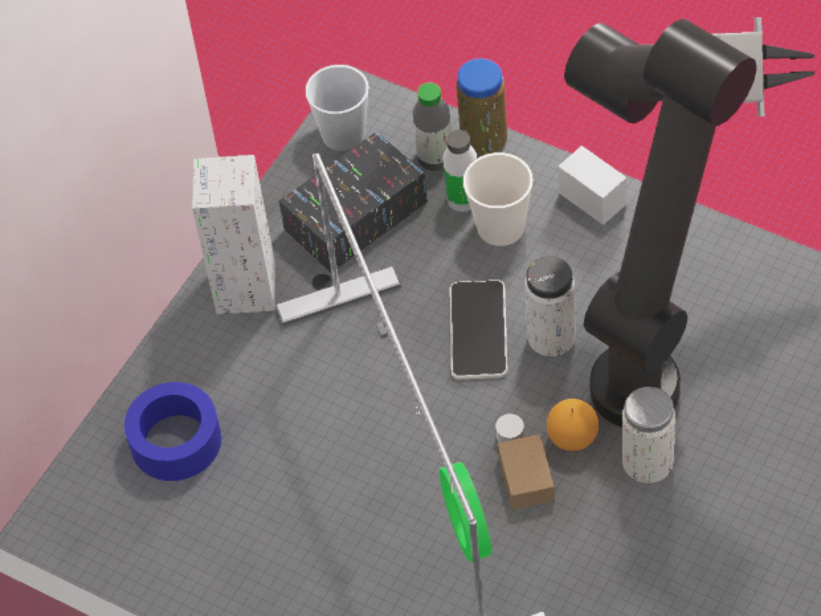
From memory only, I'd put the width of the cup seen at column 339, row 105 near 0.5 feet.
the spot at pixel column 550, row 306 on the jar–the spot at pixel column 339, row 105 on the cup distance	1.6 feet
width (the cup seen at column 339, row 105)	0.2 feet
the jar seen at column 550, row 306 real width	0.2 feet
